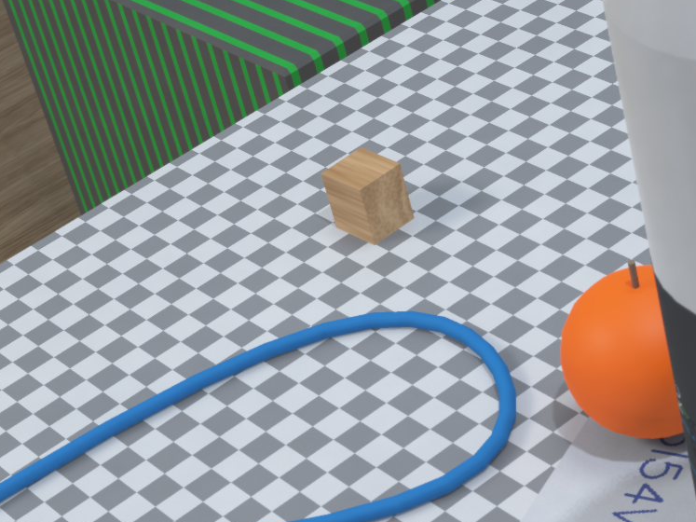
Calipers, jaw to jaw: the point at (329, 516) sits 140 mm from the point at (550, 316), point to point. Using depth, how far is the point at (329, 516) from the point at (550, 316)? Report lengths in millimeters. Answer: The stated value is 140 mm.
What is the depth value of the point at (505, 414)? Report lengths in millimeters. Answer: Depth: 805 mm.
